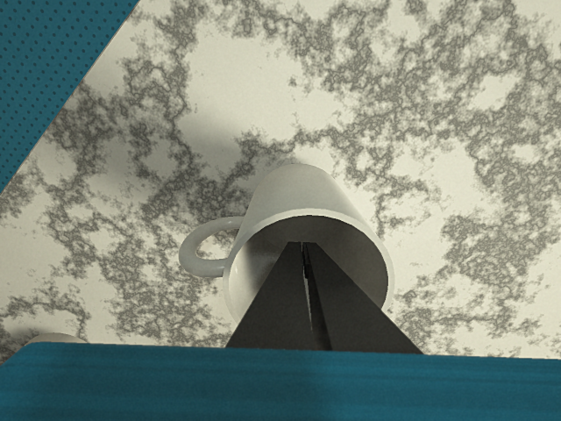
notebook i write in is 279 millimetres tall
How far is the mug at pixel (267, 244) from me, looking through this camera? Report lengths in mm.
Approx. 233 millimetres.
